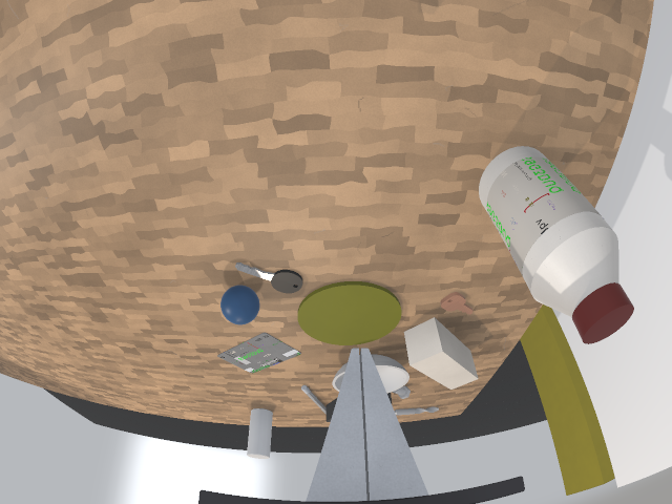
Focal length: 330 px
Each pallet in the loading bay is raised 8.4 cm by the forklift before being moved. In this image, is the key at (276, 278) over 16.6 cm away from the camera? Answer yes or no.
yes

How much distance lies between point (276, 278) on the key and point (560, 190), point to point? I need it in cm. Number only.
20.4

